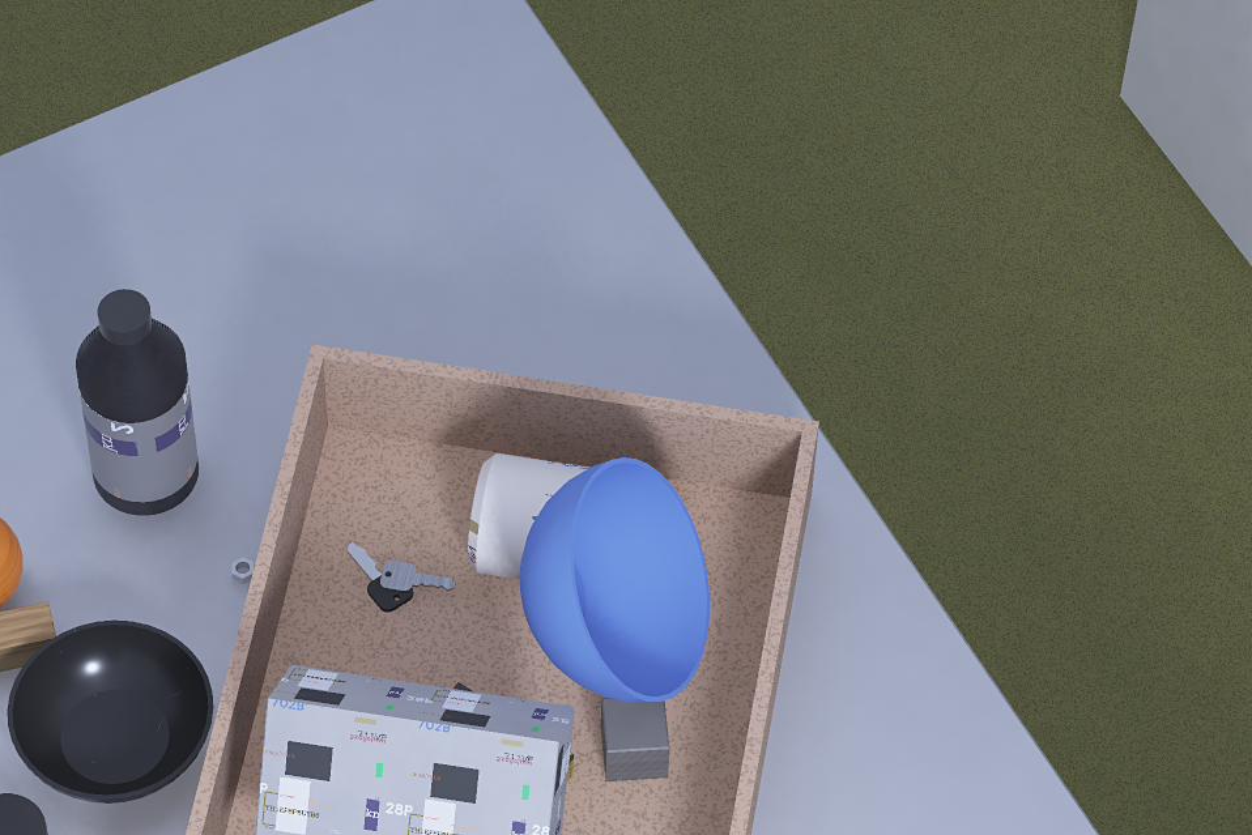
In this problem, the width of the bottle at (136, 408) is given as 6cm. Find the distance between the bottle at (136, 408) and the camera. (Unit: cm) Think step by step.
True span = 6.0 cm, as given
Endpoints: (82, 409), (190, 394)
Apparent span = √((190 − 82)² + (409 − 394)²) = 109 px
Focal length ≈ 4300 px
Depth = focal length × true span ÷ apparent span = 4300 × 6.0 ÷ 109 = 236.7 cm
